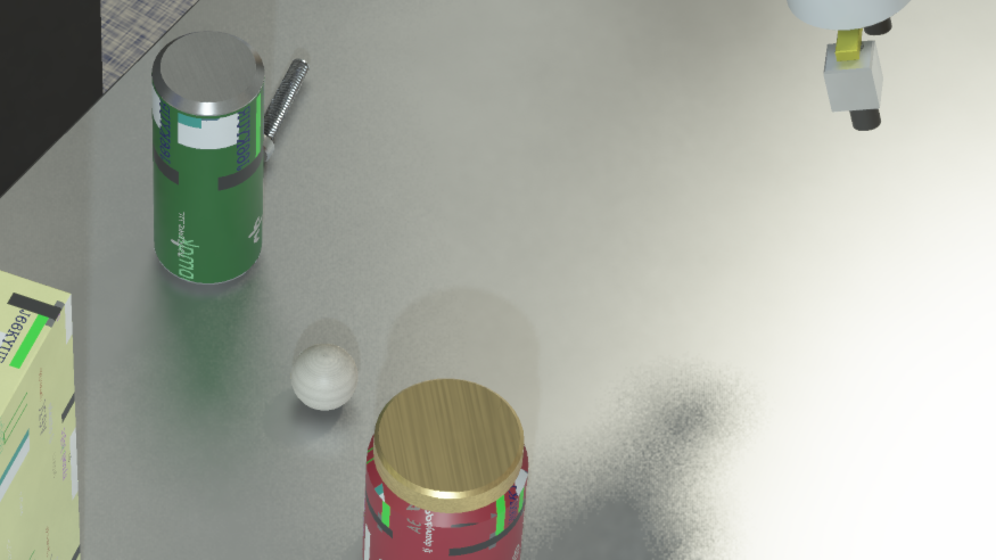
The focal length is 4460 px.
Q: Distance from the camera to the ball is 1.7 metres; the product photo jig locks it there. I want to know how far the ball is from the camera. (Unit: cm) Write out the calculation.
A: Distance = 170.0 cm (given)
There's nothing to calculate: the depth is 170.0 cm.
